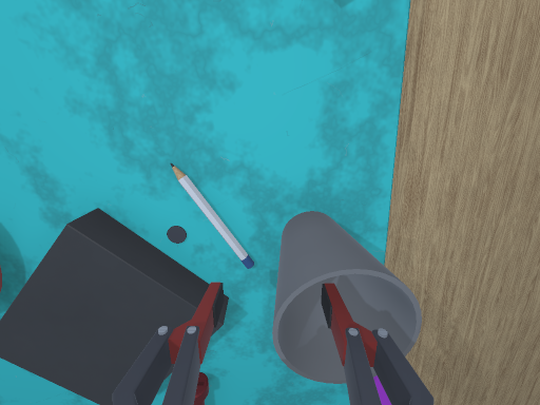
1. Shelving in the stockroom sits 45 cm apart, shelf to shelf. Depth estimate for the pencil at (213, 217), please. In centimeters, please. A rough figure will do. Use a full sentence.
In camera coordinates, the pencil at (213, 217) has a depth of 22 cm.
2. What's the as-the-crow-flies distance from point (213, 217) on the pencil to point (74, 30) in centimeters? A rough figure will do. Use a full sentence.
Measured point to point, point (213, 217) on the pencil and point (74, 30) are 18 cm apart.
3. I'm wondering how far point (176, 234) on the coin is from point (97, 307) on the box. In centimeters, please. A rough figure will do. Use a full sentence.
Measured point to point, point (97, 307) on the box and point (176, 234) on the coin are 9 cm apart.
